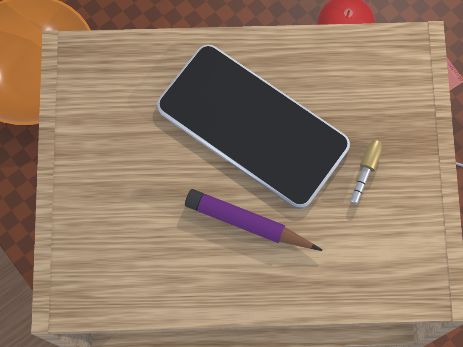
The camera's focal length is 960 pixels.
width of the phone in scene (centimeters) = 7
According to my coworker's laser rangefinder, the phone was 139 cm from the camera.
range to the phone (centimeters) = 139
